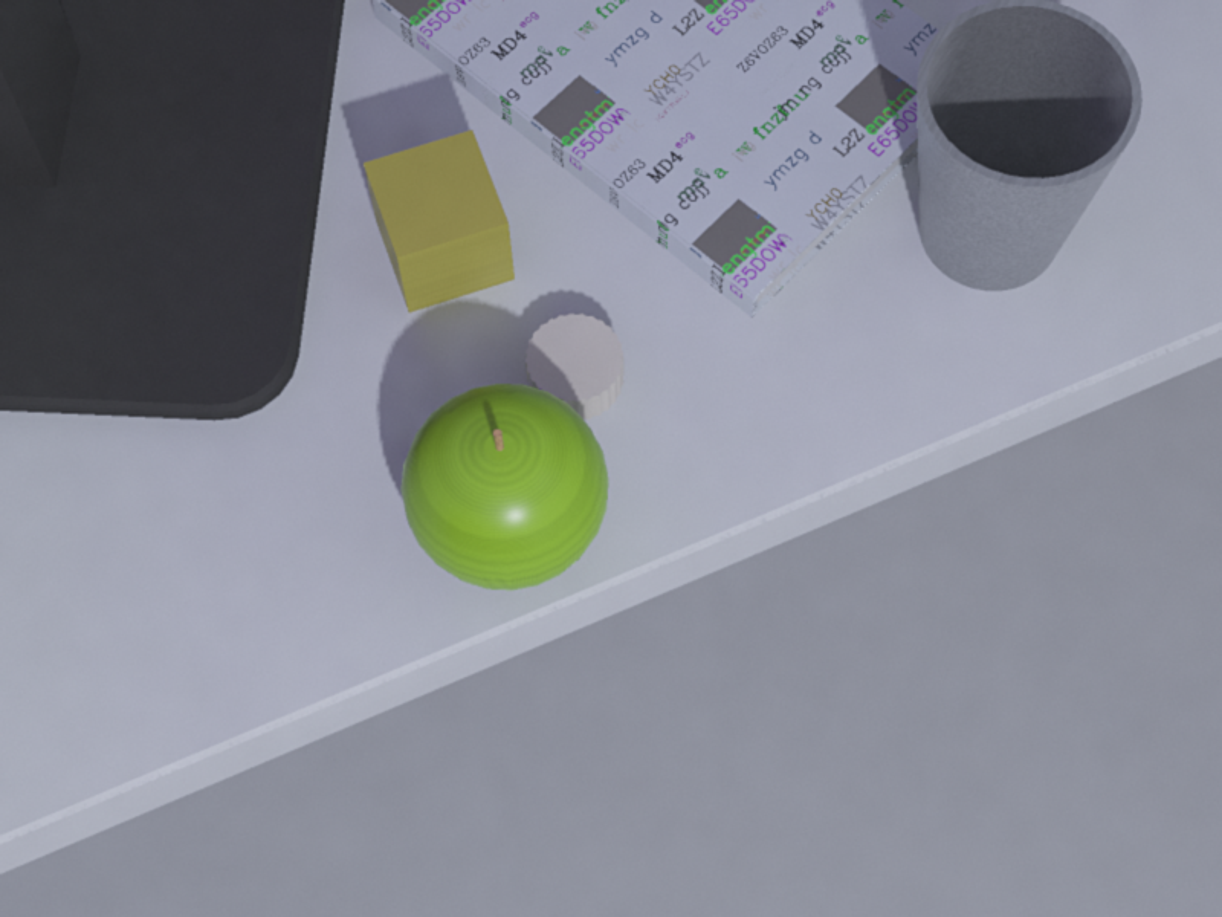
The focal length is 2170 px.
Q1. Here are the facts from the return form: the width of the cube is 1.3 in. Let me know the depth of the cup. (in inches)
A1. 23.3 in.

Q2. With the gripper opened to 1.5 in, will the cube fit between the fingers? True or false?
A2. True.

